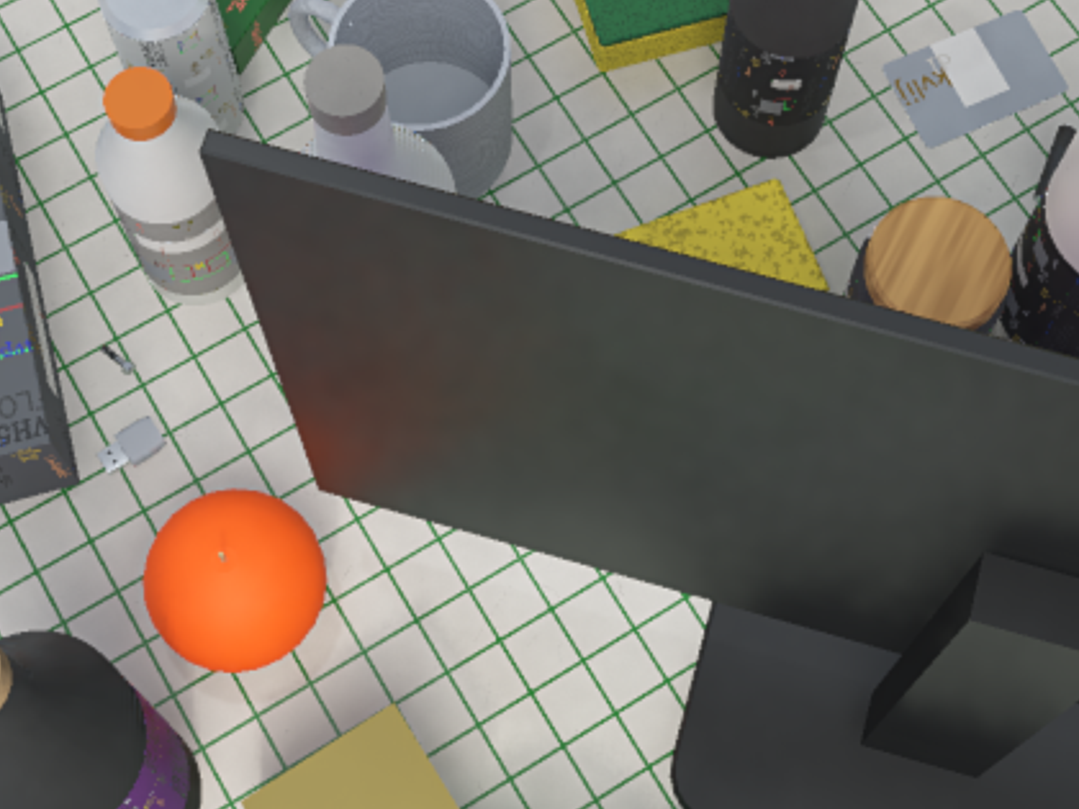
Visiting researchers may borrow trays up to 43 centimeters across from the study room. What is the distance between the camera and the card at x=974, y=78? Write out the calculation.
True size ~ 8.3 cm
Endpoints: (906, 107), (1043, 49)
Size in pixels = sqrt((1043 - 906)**2 + (107 - 49)**2) = 149 px
Focal length ~ 2110 px
Distance = focal length * true size / size in pixels = 2110 * 8.3 / 149 = 117.5 cm
